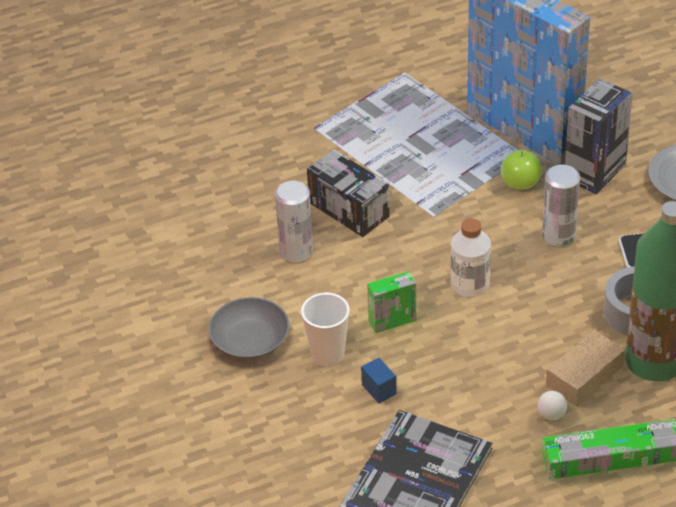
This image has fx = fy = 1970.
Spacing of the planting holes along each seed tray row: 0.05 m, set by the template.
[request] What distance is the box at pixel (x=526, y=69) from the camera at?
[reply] 3.16 m
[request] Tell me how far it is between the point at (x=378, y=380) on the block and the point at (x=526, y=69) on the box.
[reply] 0.61 m
